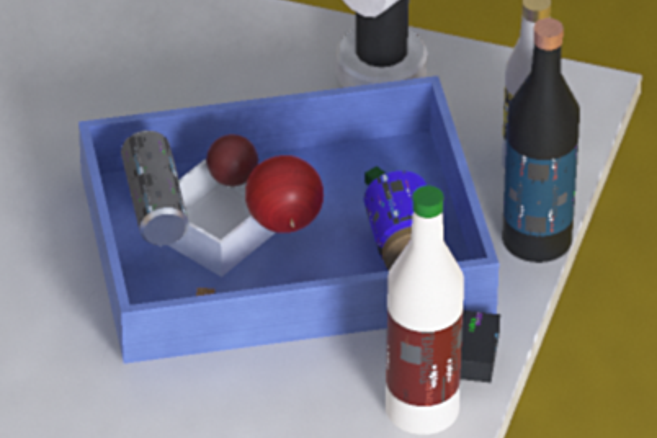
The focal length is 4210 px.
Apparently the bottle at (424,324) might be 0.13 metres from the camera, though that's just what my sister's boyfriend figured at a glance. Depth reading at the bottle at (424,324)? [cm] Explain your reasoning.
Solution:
Physical size: about 7.4 cm
Edge pixels: (387, 309), (460, 311)
Size in the image = sqrt((460 - 387)^2 + (311 - 309)^2) = 73 px
Depth = focal length * physical size / size in the image = 4210 * 7.4 / 73 = 426.8 cm
